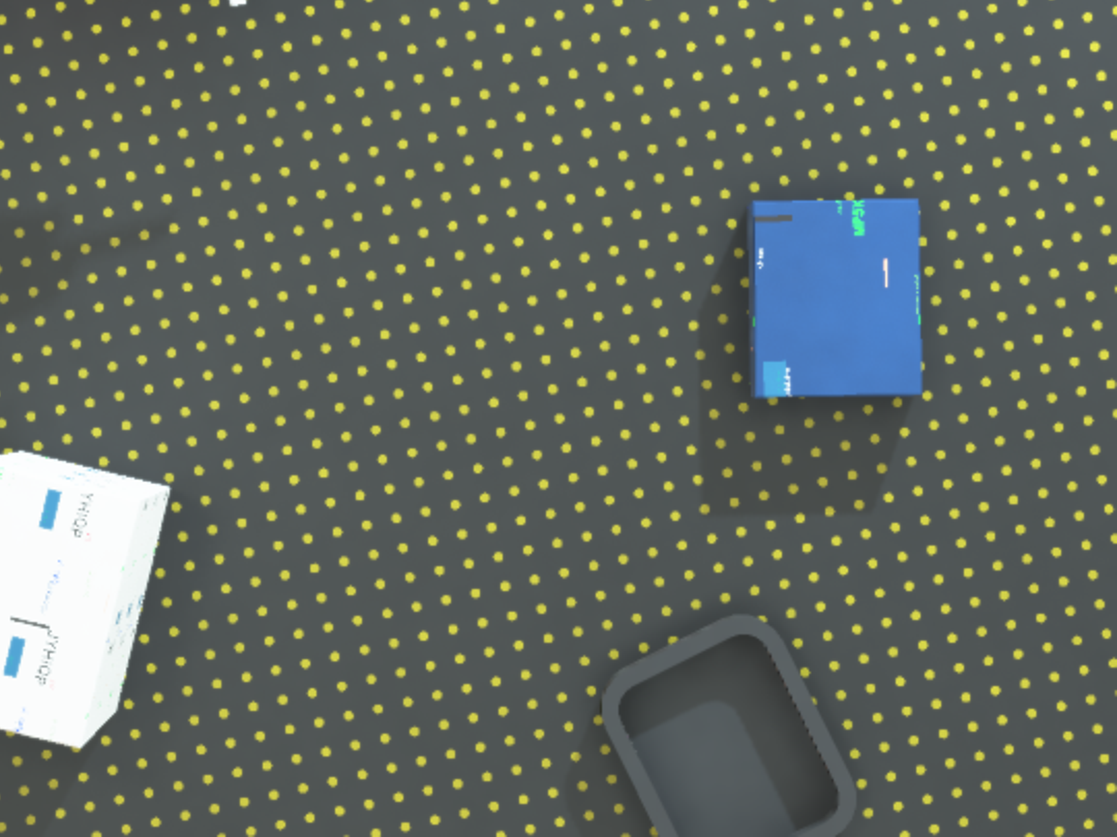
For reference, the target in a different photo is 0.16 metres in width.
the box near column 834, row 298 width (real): 0.07 metres
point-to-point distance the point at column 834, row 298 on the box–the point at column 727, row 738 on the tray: 0.19 metres
